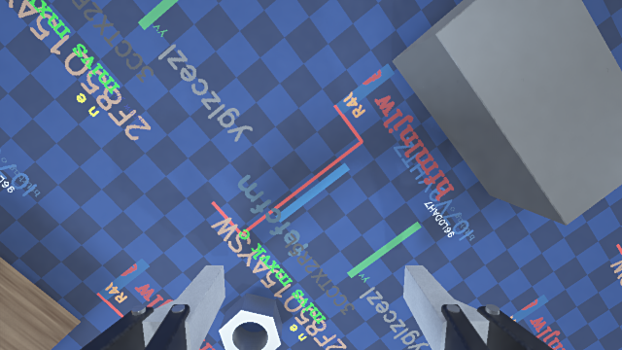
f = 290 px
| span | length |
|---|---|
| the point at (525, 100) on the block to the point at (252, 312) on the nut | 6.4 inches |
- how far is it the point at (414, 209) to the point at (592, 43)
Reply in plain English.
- It comes to 4.1 inches.
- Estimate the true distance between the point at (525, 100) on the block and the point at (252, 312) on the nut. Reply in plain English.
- 6.4 inches
